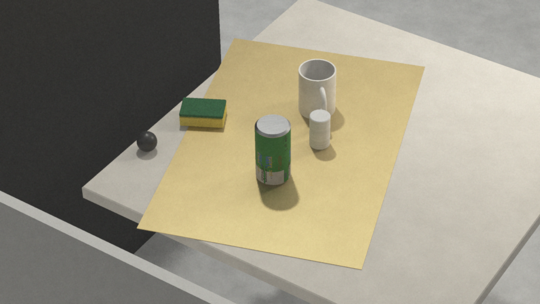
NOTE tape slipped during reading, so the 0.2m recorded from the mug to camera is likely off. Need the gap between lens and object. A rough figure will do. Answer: About 2.6m.
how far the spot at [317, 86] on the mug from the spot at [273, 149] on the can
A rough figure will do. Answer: About 0.2m.
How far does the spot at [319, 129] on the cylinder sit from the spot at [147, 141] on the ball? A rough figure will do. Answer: About 0.3m.
